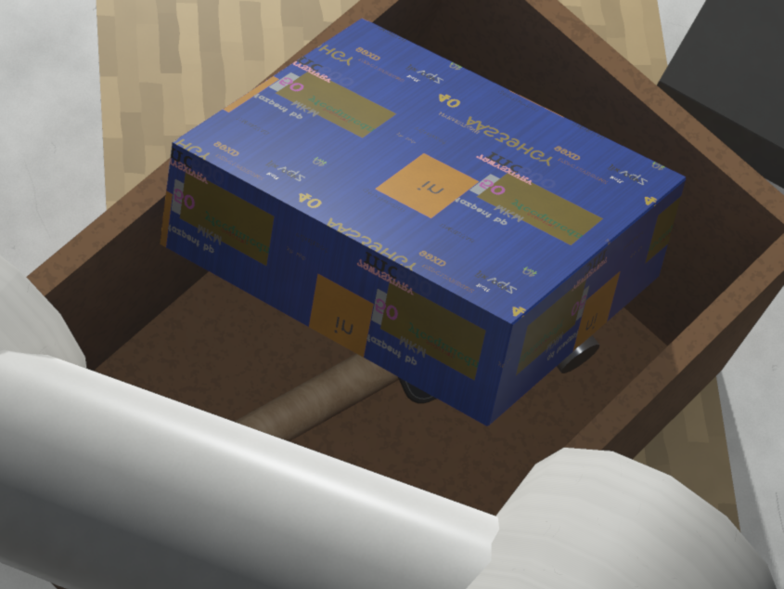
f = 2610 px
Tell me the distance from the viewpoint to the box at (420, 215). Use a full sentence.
The camera is separated from the box at (420, 215) by 4.1 feet.
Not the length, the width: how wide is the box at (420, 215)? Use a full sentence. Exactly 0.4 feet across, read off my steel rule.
The true width of the box at (420, 215) is 0.4 feet.
